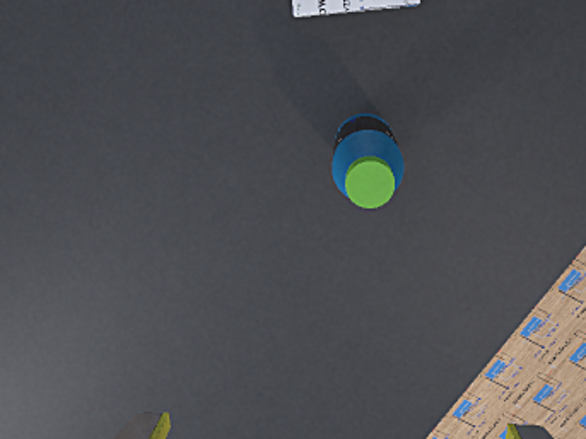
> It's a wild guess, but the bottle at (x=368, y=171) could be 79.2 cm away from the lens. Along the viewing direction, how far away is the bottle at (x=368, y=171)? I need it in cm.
28.5 cm
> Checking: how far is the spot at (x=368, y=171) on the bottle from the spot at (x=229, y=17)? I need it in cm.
18.5 cm
